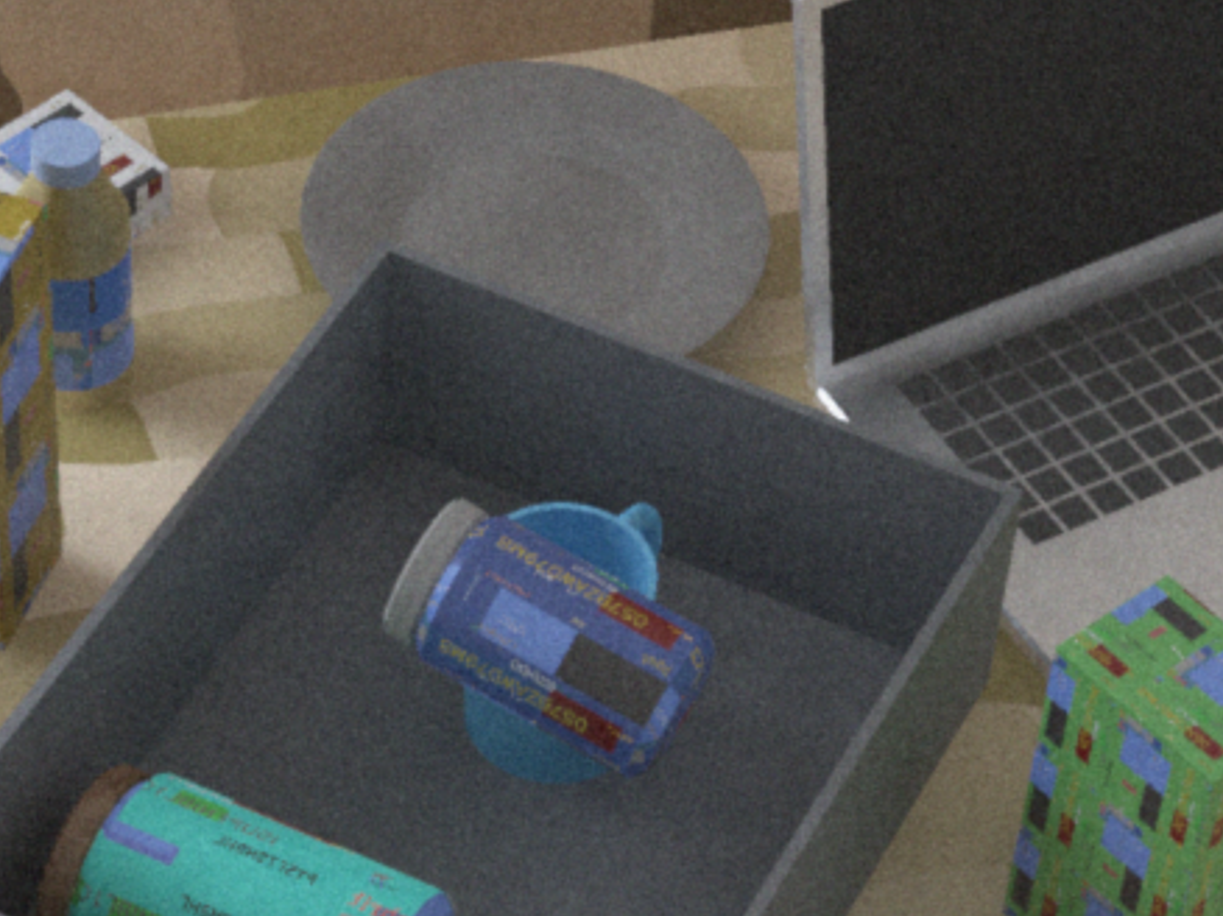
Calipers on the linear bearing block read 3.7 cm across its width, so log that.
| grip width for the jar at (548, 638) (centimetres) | 6 |
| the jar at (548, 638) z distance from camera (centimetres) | 184 |
